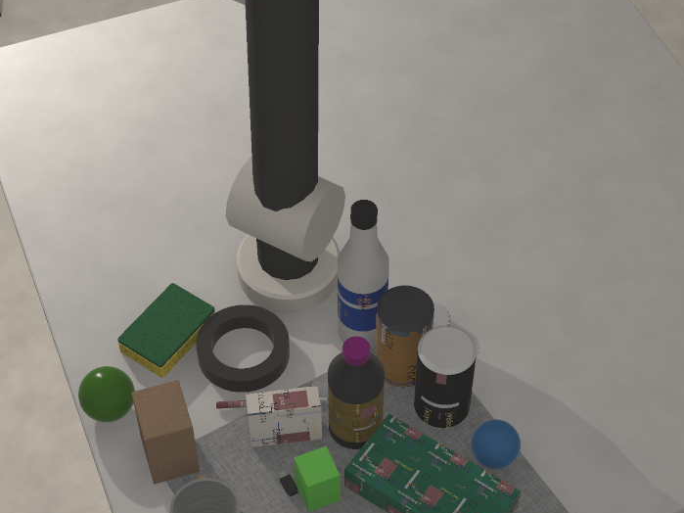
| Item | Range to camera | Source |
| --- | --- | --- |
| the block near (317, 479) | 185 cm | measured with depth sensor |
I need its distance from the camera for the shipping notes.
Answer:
Along the camera's viewing axis, the block near (317, 479) is 185 cm out.
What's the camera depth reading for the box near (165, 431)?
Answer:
Along the camera's viewing axis, the box near (165, 431) is 184 cm out.
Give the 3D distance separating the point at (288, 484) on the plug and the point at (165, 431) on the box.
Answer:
As the crow flies, the point at (288, 484) on the plug to the point at (165, 431) on the box is 18 cm.
